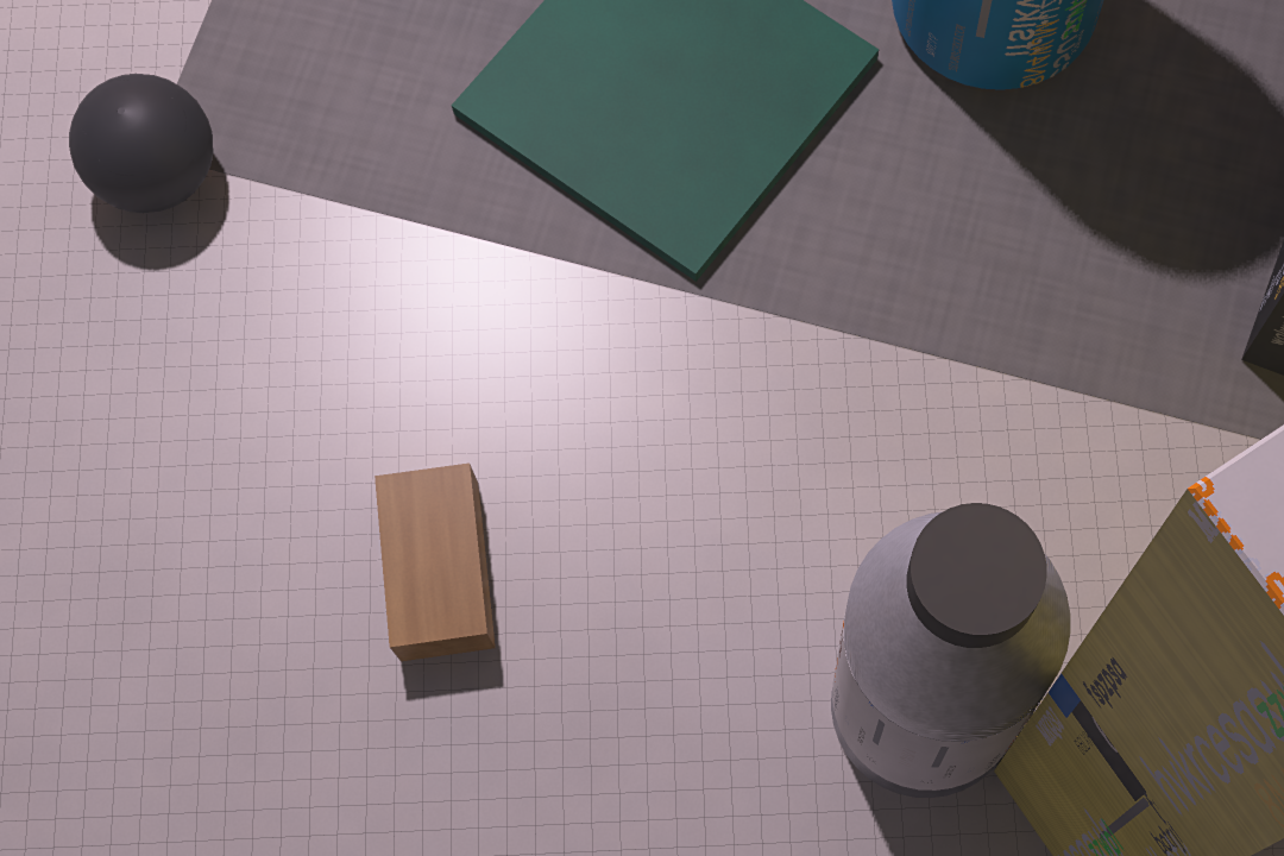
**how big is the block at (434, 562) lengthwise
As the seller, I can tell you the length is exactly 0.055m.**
0.055m

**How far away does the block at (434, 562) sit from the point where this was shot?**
roughly 0.585m

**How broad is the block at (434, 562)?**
roughly 0.03m

